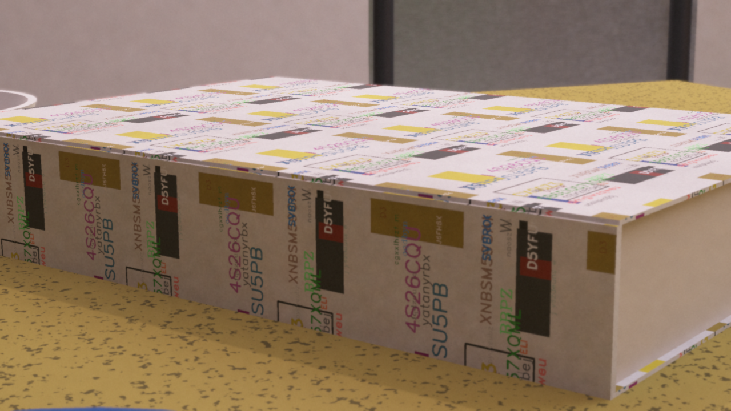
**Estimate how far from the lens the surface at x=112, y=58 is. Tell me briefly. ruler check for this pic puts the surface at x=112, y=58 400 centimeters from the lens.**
The answer is 400 centimeters.

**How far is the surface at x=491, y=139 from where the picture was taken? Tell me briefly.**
It's 39.9 centimeters away.

